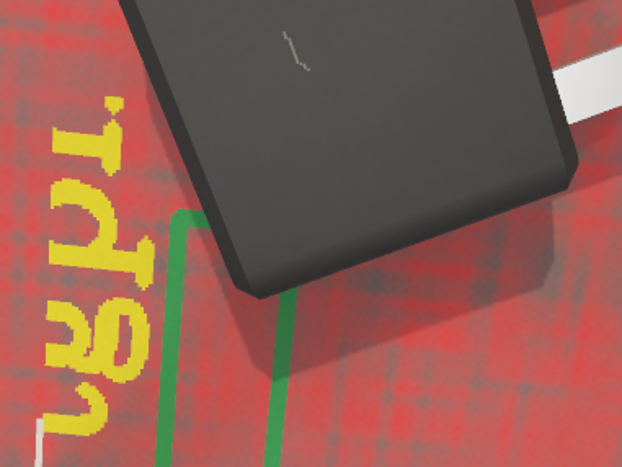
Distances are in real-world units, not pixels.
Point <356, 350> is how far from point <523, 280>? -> About 2.4 cm.
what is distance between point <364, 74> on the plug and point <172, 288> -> About 4.1 cm.
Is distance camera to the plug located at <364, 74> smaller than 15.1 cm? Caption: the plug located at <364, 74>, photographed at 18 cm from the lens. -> No.
